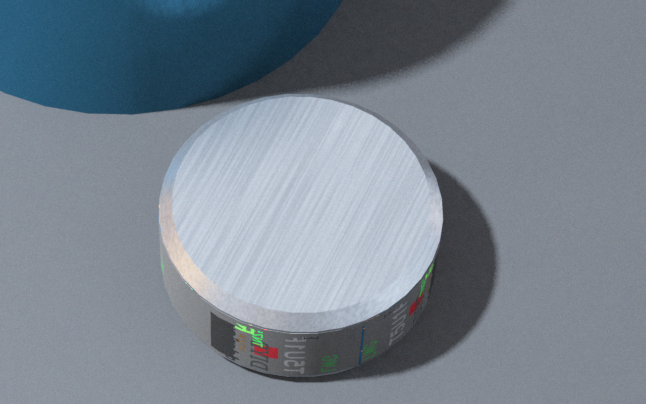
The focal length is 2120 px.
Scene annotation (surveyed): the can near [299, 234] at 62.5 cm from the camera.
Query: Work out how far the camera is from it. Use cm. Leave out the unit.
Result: 62.5
